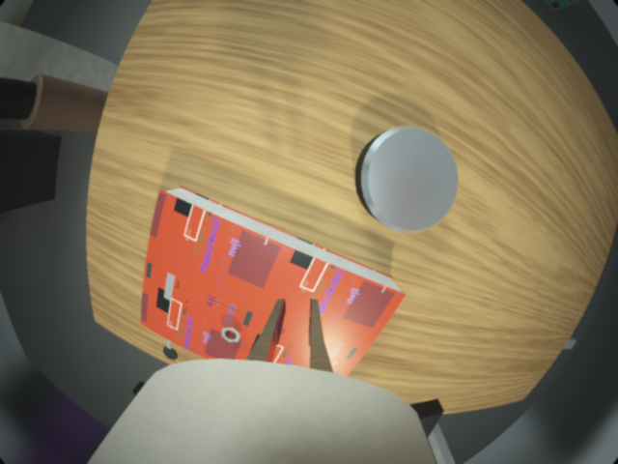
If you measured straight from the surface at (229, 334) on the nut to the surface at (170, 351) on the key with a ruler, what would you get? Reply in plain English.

The vector from the surface at (229, 334) on the nut to the surface at (170, 351) on the key has a length of 5.3 inches.

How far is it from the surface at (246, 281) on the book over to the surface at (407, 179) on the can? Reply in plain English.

The 3D distance between the surface at (246, 281) on the book and the surface at (407, 179) on the can comes to 5.7 inches.

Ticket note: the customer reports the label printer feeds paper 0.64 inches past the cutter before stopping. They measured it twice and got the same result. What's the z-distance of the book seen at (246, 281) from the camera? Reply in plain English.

The distance from the camera to the book seen at (246, 281) is 7.1 inches.

